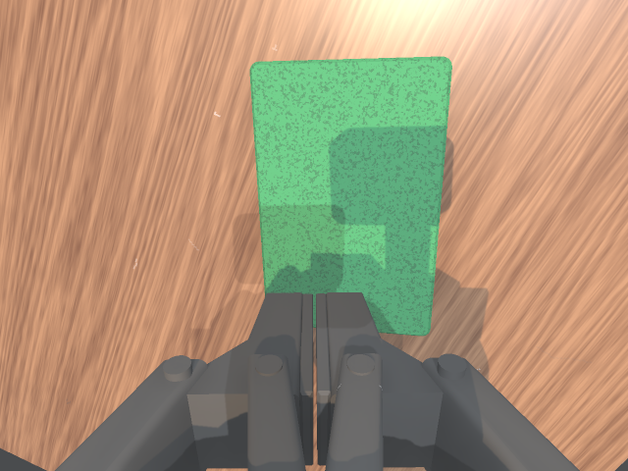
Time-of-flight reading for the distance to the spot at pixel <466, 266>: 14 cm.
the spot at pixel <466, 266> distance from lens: 14 cm.
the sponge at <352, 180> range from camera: 11 cm.
